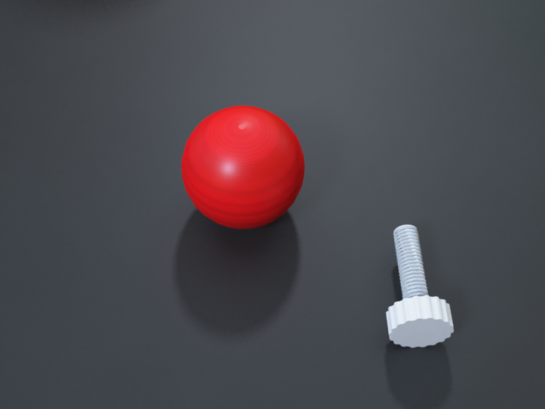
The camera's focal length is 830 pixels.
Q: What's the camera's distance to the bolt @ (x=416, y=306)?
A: 24cm
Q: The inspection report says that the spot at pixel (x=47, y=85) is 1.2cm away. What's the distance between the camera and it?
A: Roughly 31.7cm. The 1.2cm figure must have the wrong number or unit.
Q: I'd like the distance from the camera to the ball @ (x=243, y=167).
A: 24.9cm
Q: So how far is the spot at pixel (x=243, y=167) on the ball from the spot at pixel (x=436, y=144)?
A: 8.7cm
